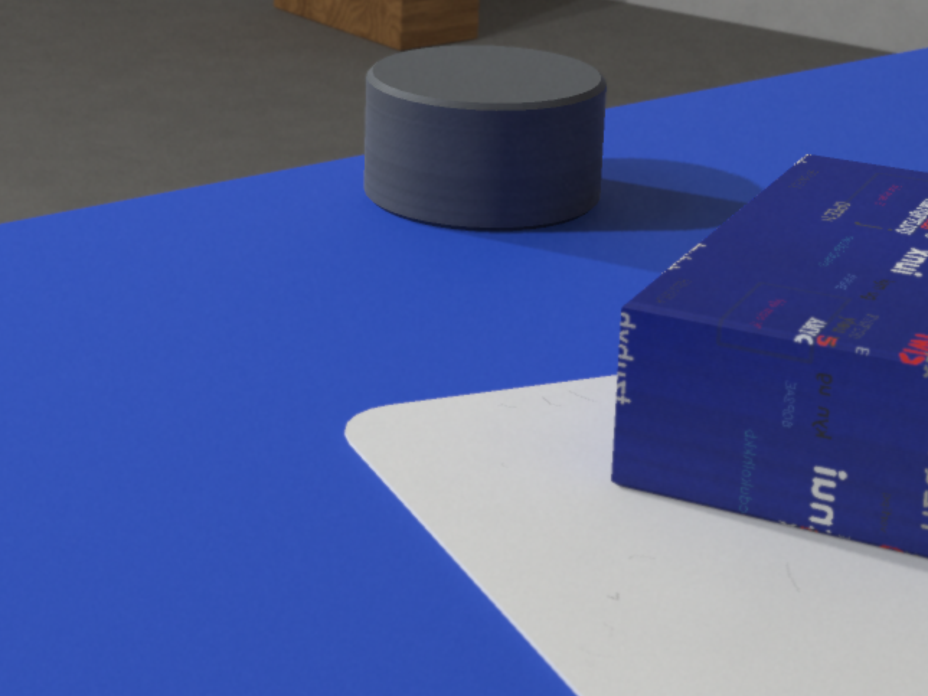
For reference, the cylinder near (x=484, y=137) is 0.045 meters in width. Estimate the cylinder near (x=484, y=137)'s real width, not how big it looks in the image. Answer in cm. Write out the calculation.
Physical span = 4.5 cm (as stated)
There's nothing to calculate: the width is 4.5 cm.
